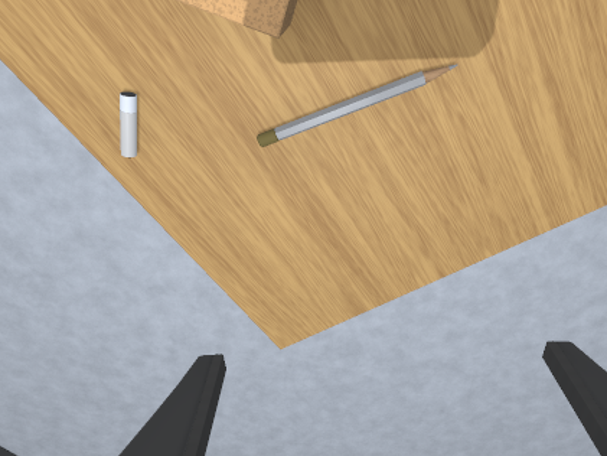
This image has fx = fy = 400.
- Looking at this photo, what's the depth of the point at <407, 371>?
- Its depth is about 145 cm.
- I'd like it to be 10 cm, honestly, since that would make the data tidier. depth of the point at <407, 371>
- Estimated at 145 cm.
